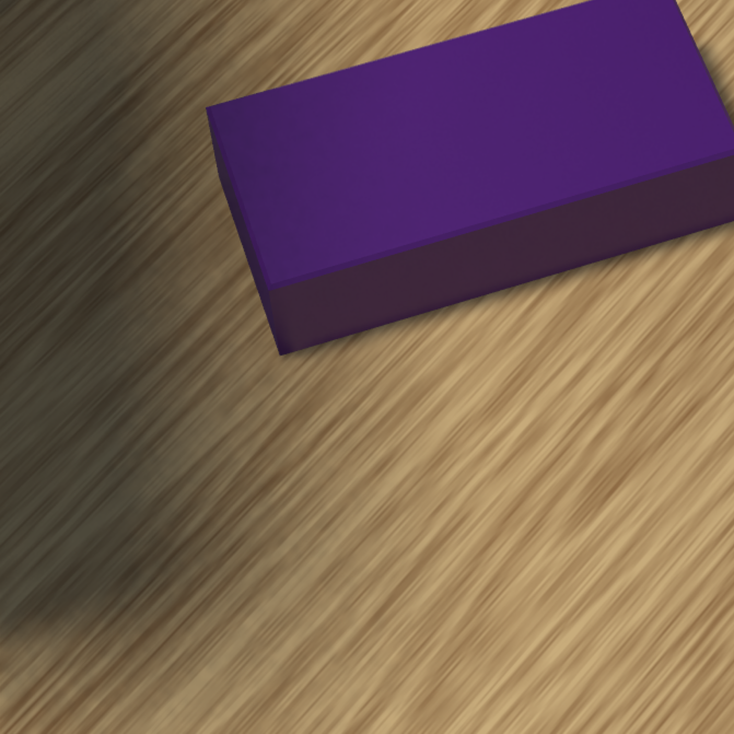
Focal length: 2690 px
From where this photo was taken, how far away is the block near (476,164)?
It's roughly 53.5 centimeters from the lens.
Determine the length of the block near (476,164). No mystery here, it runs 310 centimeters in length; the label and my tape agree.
Roughly 10 centimeters. The 310 centimeters figure must have the wrong number or unit.
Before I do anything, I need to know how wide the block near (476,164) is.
That'd be about 5.2 centimeters.
